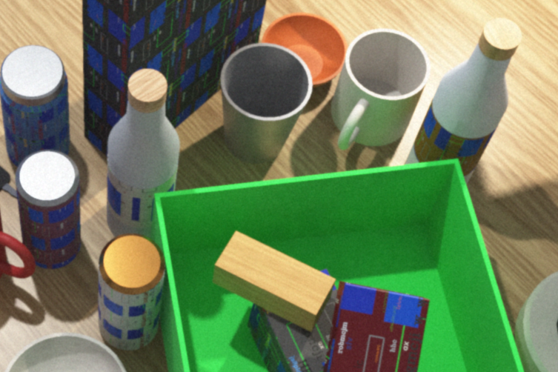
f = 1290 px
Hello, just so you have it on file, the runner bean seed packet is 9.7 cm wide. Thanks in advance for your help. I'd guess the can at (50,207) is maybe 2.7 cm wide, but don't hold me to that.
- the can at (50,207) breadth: 5.1 cm
